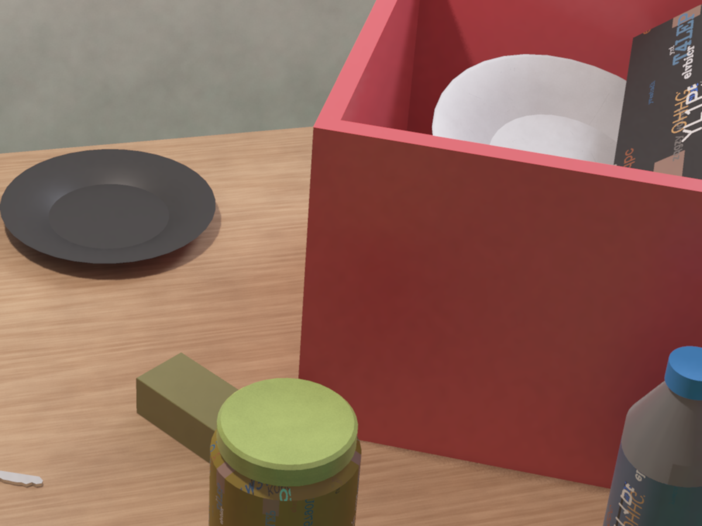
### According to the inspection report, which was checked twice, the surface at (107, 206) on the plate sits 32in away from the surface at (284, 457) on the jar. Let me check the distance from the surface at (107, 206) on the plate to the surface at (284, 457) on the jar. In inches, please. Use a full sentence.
A string stretched from the surface at (107, 206) on the plate to the surface at (284, 457) on the jar would measure 32in.

